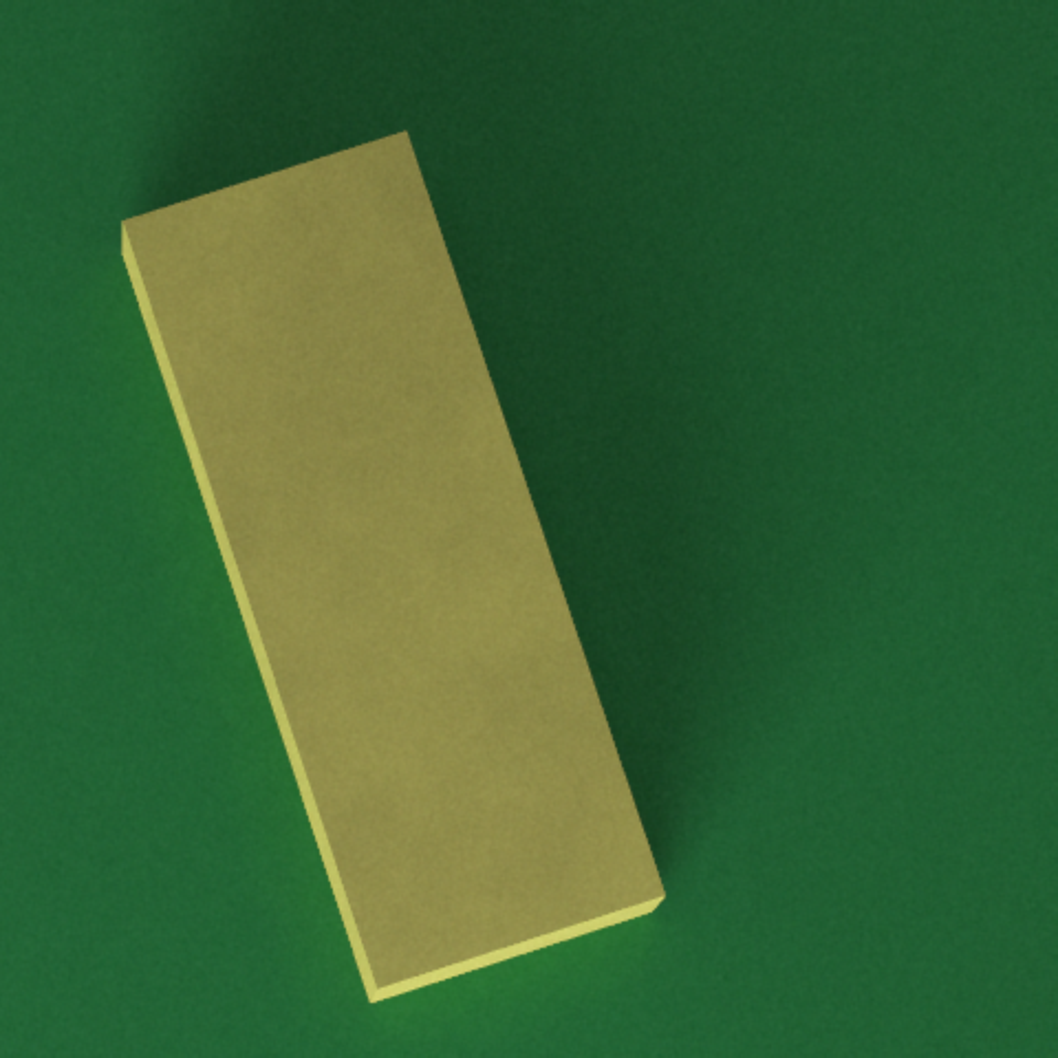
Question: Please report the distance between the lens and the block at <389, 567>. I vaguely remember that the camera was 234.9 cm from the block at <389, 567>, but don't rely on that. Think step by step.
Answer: Actual size ≈ 5.5 cm
Endpoints: (243, 613), (536, 516)
Apparent size = √((536 - 243)² + (613 - 516)²) = 309 px
Focal length ≈ 6520 px
Distance = focal length · actual size / apparent size = 6520 · 5.5 / 309 = 116.1 cm
